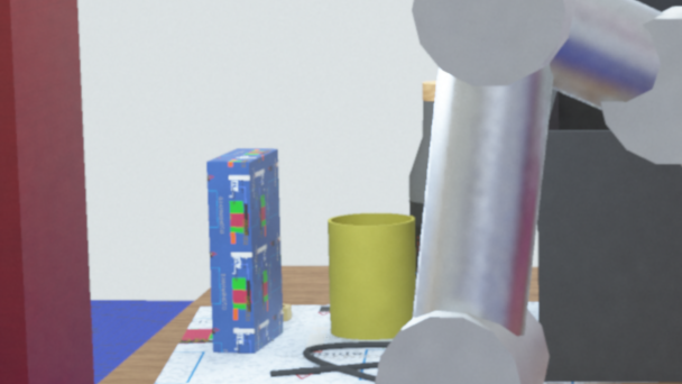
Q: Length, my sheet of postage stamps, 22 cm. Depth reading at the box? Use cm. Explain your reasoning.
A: Real span ≈ 19.0 cm
Edge pixels: (242, 148), (248, 352)
Apparent span = sqrt((248 - 242)^2 + (352 - 148)^2) = 204 px
Focal length ≈ 2430 px
Distance from the camera = focal length * real span / apparent span = 2430 * 19.0 / 204 = 226.3 cm
